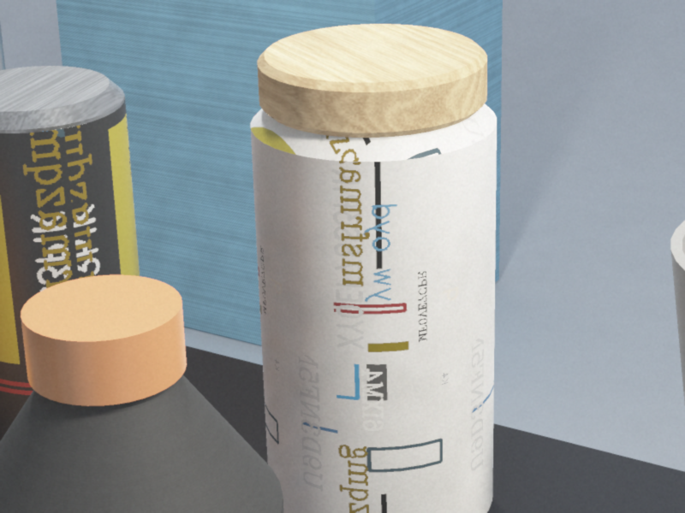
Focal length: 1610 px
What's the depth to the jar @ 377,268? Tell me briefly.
Somewhere near 43.1 cm.

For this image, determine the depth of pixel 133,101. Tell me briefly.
207.6 cm, roughly.

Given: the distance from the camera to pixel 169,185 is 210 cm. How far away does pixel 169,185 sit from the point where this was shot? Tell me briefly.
According to the information above, 210 cm.

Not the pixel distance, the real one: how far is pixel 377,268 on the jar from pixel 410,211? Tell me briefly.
I get 1.8 cm.

